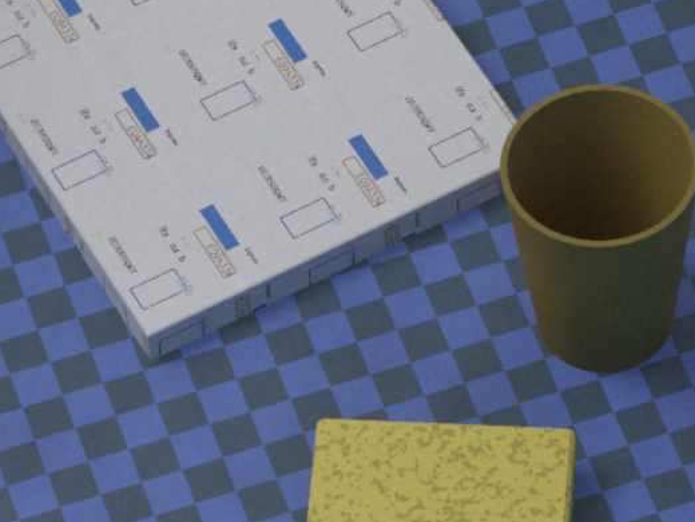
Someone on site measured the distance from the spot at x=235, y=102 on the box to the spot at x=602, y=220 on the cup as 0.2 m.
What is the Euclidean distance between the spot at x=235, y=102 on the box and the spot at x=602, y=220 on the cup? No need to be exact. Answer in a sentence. A straight line from the spot at x=235, y=102 on the box to the spot at x=602, y=220 on the cup would be 0.2 m long.
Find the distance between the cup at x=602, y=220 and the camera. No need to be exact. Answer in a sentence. Relative to the camera, the cup at x=602, y=220 sits at a depth of 3.5 m.
